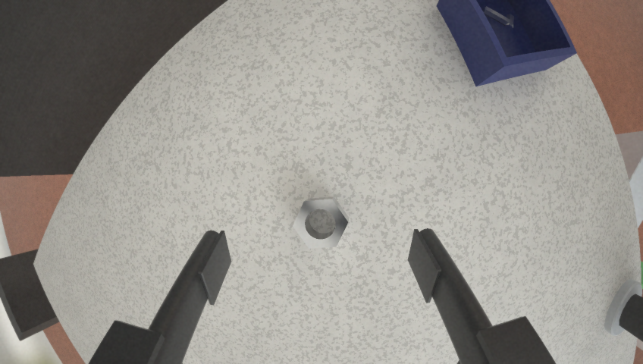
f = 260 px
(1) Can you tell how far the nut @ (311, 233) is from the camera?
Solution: Estimated at 21.1 cm.
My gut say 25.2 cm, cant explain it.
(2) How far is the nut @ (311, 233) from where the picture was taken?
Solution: The depth is 21.1 cm.
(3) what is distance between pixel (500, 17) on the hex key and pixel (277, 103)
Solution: I get 24.2 cm.
